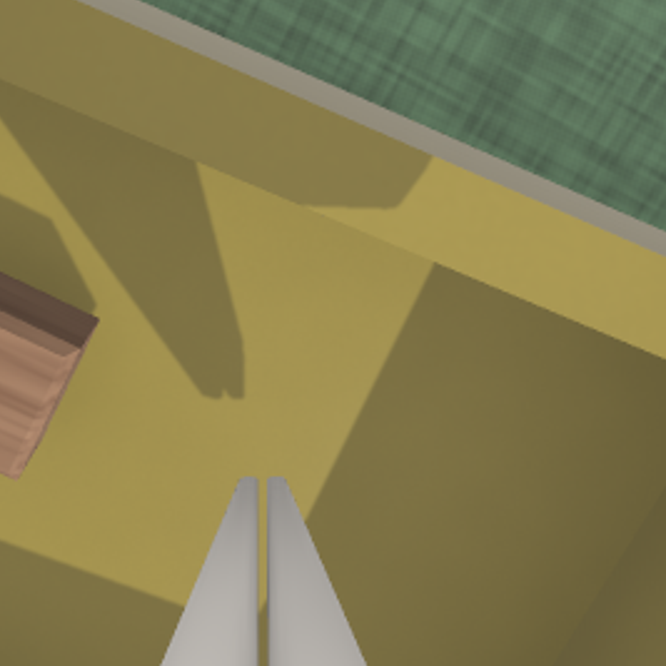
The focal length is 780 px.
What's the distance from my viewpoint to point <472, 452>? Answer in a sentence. Point <472, 452> is at a depth of 12 centimetres.
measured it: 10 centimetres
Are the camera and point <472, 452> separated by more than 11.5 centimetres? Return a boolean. false
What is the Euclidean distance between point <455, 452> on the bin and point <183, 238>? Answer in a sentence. A string stretched from point <455, 452> on the bin to point <183, 238> would measure 4.3 centimetres.
